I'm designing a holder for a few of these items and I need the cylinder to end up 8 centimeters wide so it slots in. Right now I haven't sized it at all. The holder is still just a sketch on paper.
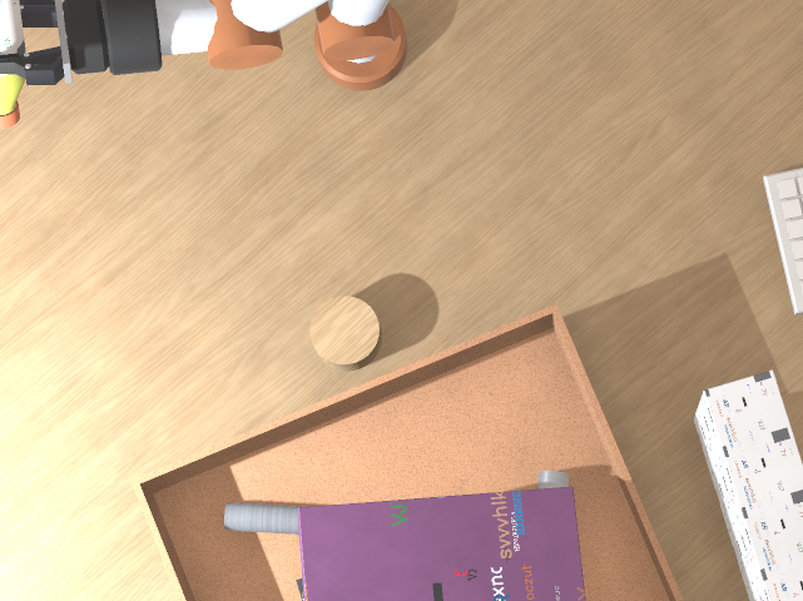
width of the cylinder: 6 centimeters
